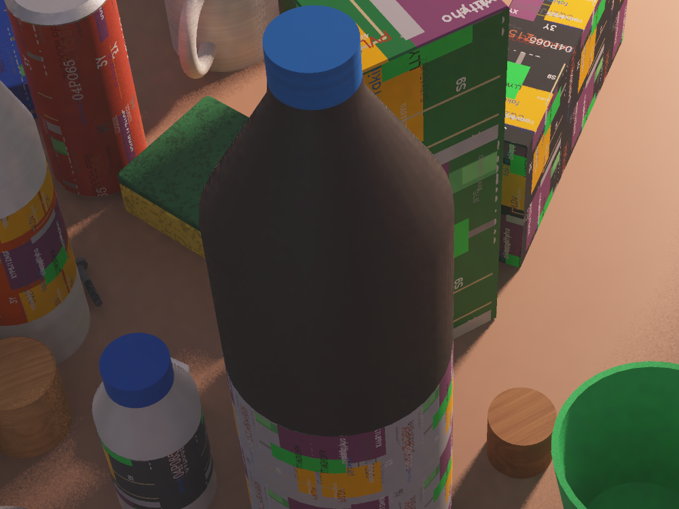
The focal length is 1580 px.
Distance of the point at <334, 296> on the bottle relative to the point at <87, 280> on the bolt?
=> 33.1 centimeters.
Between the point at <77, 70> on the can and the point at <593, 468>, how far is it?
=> 31.7 centimeters.
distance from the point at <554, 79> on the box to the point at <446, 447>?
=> 22.4 centimeters.
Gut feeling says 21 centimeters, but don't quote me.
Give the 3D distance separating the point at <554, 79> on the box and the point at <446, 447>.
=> 22.4 centimeters.
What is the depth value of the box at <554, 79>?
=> 77.4 centimeters.
